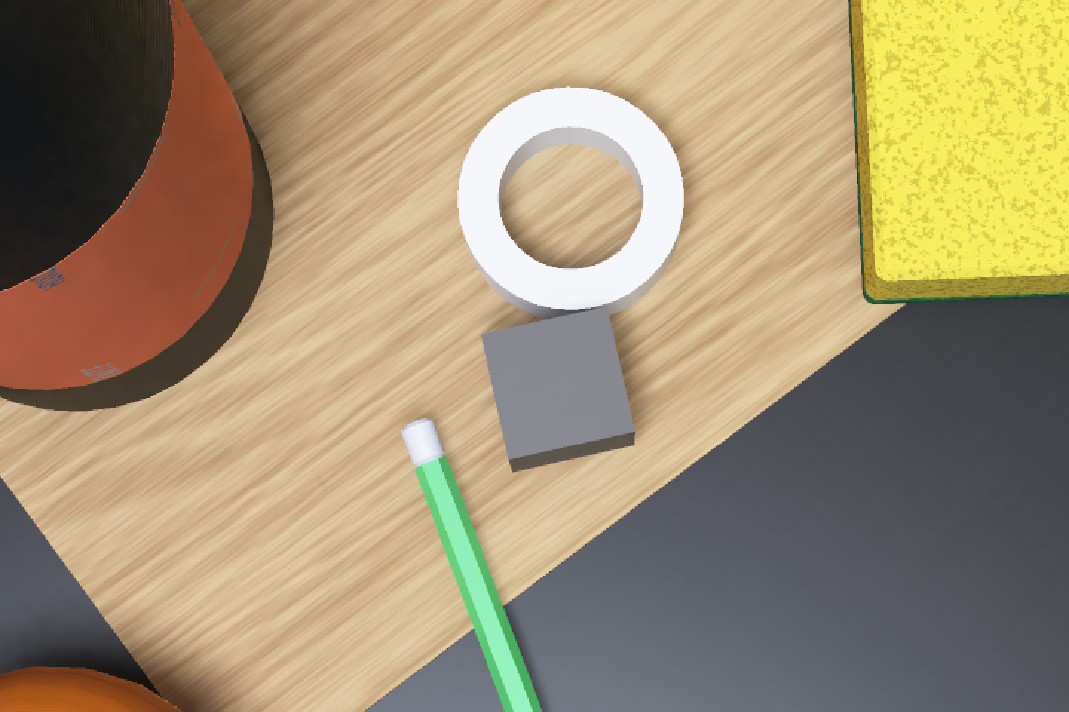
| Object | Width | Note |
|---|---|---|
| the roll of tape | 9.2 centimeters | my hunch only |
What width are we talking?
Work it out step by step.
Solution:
Distance ≈ 66.1 cm
Edge pixels: (459, 208), (683, 196)
Apparent span = √((683 - 459)² + (208 - 196)²) = 224 px
Focal length ≈ 3010 px
Physical span = distance · apparent span / focal length = 66.1 · 224 / 3010 = 4.9 cm
